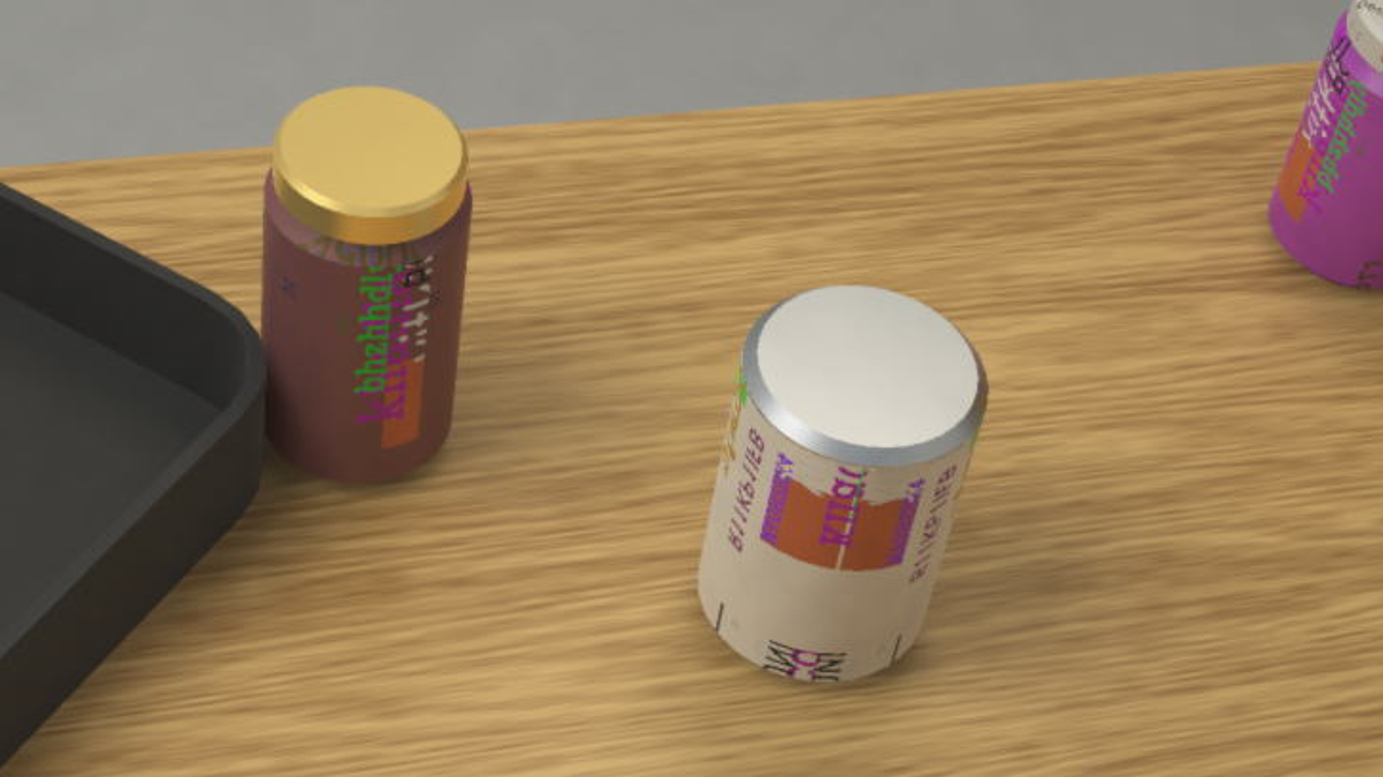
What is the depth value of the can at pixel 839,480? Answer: 82 centimeters
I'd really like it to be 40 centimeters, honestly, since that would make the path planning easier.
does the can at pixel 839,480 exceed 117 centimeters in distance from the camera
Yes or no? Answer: No
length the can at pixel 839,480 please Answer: 13 centimeters
